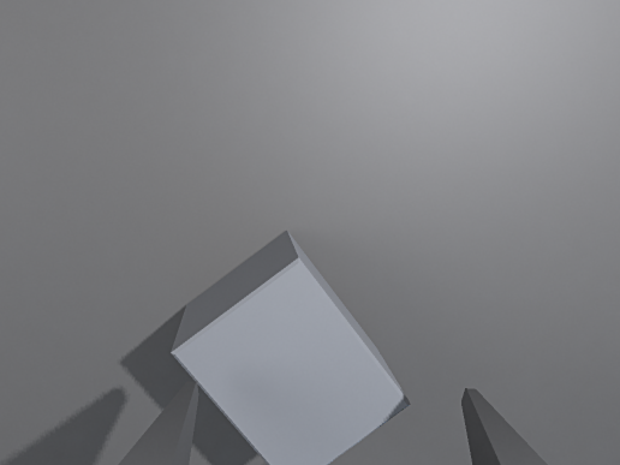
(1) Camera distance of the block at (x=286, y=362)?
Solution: 0.161 m.
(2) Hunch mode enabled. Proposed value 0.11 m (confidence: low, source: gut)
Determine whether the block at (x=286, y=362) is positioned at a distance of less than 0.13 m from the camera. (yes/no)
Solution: No.
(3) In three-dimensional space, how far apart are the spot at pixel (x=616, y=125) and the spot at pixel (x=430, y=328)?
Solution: 0.106 m.
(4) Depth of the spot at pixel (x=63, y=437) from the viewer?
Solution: 0.205 m.
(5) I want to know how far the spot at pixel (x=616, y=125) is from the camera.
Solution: 0.208 m.
